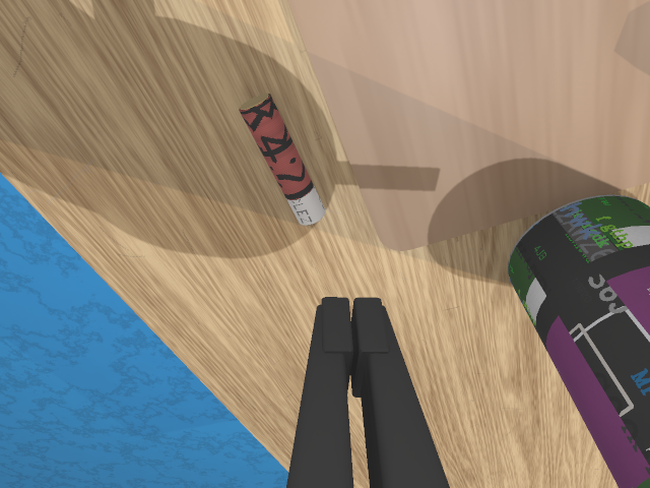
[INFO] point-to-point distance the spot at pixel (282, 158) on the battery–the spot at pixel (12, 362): 1514 mm
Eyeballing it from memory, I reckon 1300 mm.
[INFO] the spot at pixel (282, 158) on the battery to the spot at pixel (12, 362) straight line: 1514 mm
